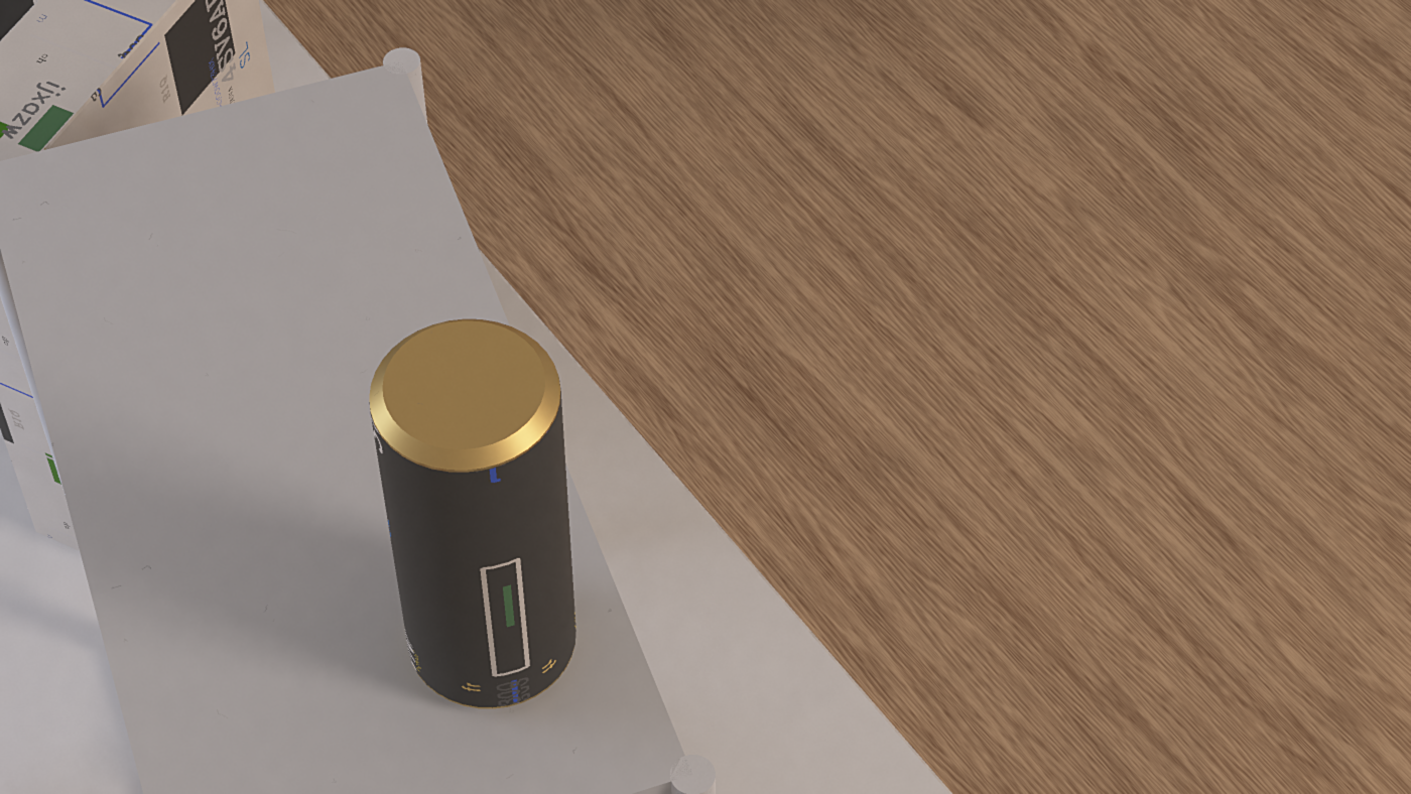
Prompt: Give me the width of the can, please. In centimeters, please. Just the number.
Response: 5.2

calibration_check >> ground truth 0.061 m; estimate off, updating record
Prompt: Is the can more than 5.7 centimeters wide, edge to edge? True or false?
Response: true

